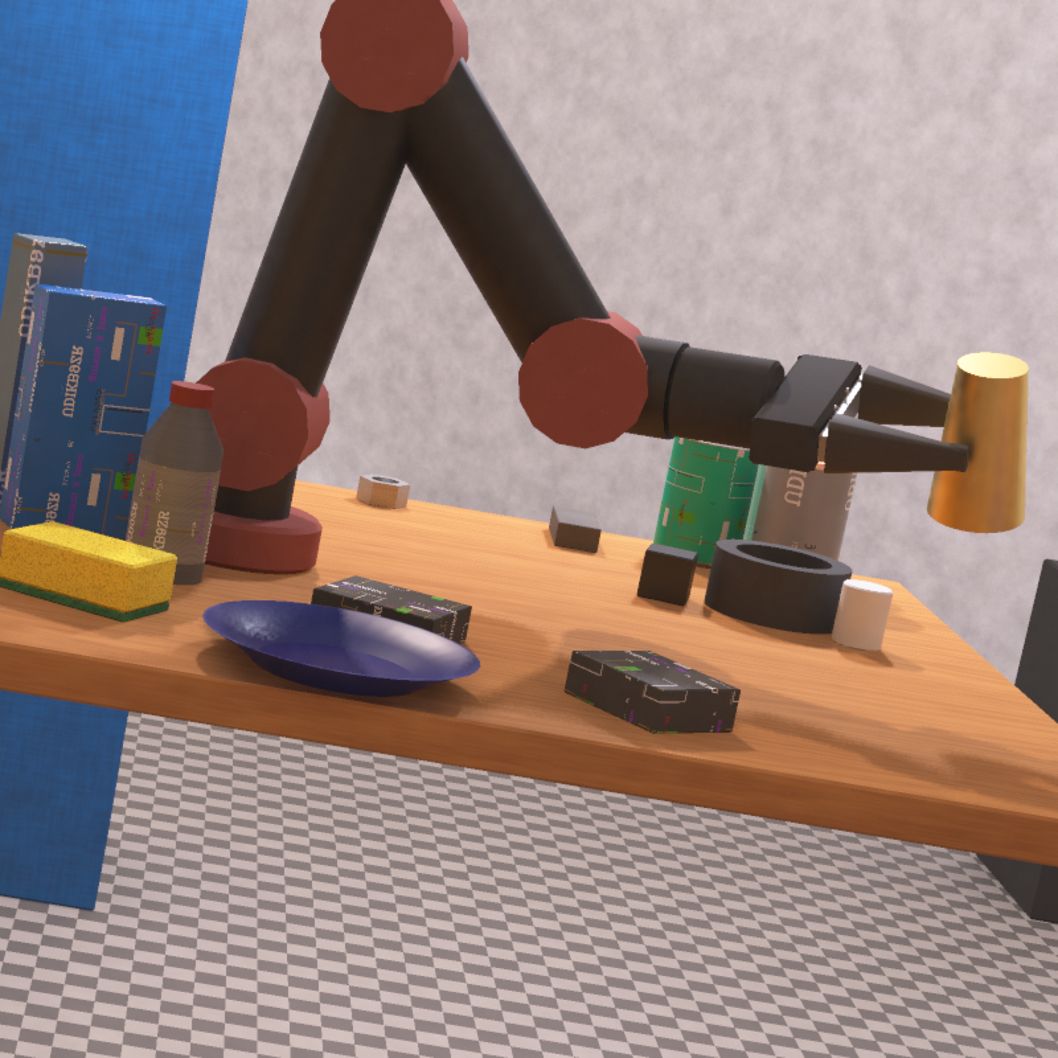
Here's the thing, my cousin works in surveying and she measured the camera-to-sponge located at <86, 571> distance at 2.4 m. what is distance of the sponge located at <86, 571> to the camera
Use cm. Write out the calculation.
Distance from the camera = 240.0 cm, as given
There's nothing to calculate: the depth is 240.0 cm.
